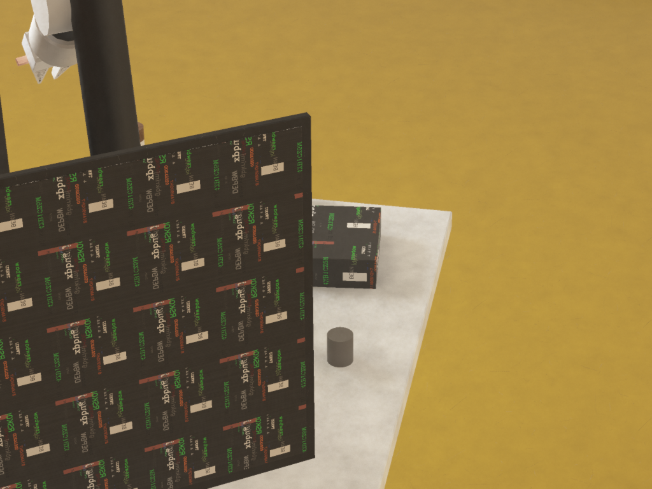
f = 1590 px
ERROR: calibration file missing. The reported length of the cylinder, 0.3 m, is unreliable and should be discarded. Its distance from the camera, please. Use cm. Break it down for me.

Actual size ≈ 4.9 cm
Opposite edges: (340, 327), (340, 367)
Size in pixels = 367 - 327 = 40 px
Distance from the camera = focal length * actual size / size in pixels = 1590 * 4.9 / 40 = 194.8 cm
